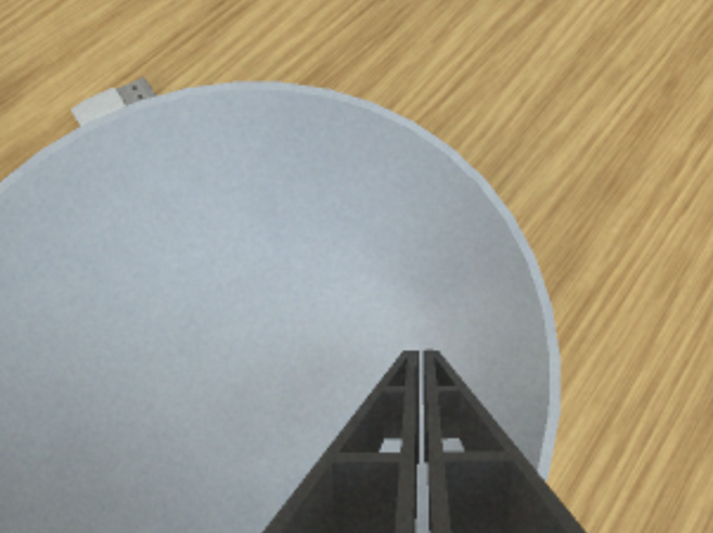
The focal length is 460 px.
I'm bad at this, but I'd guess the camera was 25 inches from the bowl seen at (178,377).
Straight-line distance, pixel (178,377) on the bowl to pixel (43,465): 1.6 inches.
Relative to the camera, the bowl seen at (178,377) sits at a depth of 6.6 inches.
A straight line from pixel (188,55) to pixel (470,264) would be 6.3 inches long.
